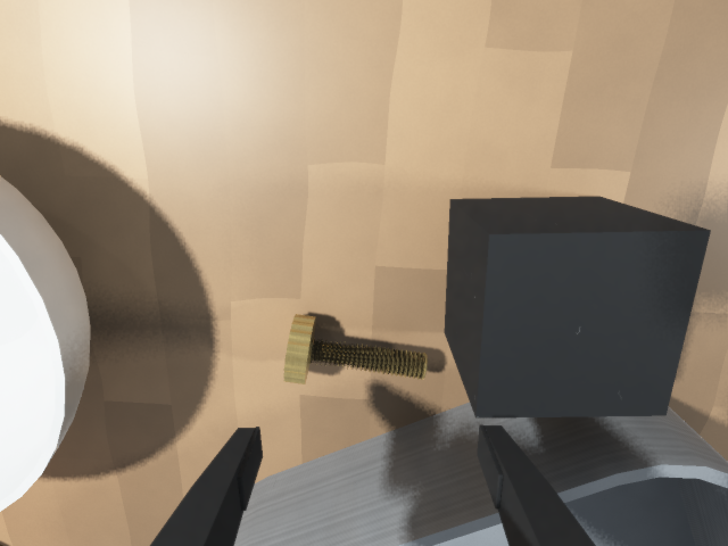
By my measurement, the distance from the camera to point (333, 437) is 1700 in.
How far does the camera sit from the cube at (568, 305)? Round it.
The cube at (568, 305) sits about 5 in away.
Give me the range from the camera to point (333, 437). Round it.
1700 in can't be right. It looks like about 9 in.
